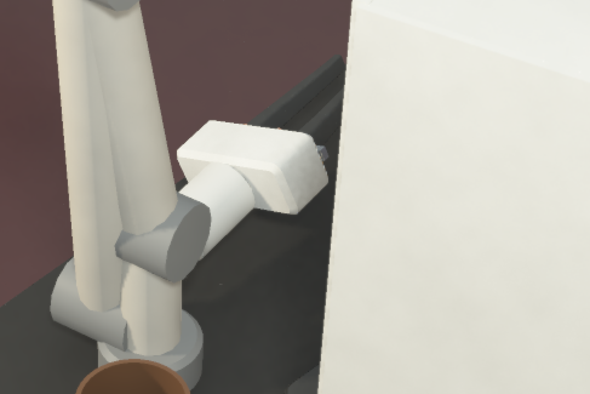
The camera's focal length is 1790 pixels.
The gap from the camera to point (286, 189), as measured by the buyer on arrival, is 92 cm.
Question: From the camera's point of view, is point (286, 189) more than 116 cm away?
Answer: no

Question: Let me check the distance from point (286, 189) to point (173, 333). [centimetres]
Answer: around 10 cm

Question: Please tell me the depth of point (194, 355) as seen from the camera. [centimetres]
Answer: around 88 cm

